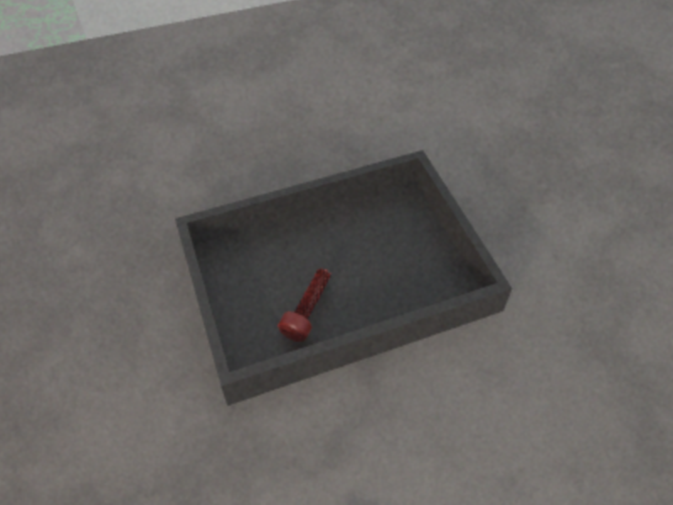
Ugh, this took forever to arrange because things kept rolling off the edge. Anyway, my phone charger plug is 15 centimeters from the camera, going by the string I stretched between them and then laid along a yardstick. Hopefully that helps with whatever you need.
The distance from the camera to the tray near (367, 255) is 52.4 centimeters.
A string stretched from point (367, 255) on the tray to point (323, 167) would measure 10.7 centimeters.
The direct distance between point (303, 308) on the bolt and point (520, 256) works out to 18.5 centimeters.
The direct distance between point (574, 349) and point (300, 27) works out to 45.2 centimeters.
